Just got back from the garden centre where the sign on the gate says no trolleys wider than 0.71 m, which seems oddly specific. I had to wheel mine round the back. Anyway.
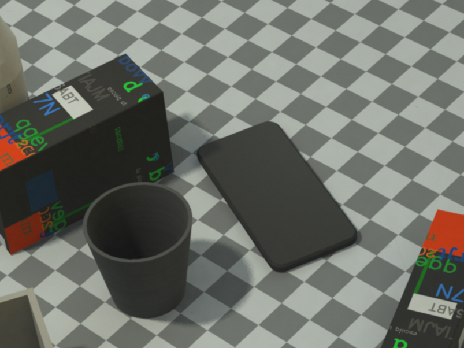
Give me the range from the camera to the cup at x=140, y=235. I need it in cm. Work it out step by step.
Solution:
Real size ≈ 7.7 cm
Edge pixels: (88, 244), (188, 254)
Size in pixels = √((188 − 88)² + (254 − 244)²) = 100 px
Focal length ≈ 1740 px
Depth = focal length × real size ÷ size in pixels = 1740 × 7.7 ÷ 100 = 134.0 cm
